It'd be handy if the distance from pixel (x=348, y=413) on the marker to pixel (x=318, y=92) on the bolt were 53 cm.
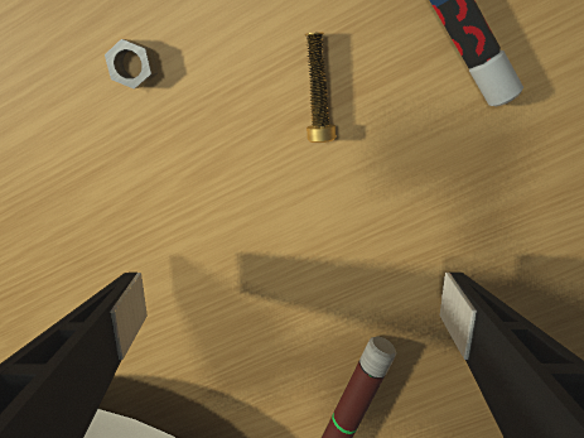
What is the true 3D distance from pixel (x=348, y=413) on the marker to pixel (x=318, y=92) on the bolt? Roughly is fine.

Around 12 cm.

